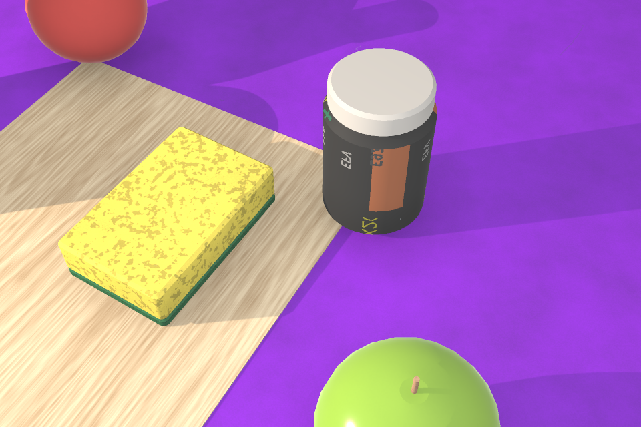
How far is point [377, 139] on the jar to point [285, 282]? In the real scene, point [377, 139] on the jar and point [285, 282] are separated by 10.1 centimetres, point to point.
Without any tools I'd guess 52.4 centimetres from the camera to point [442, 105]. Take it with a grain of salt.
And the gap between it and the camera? The depth of point [442, 105] is 53 centimetres.
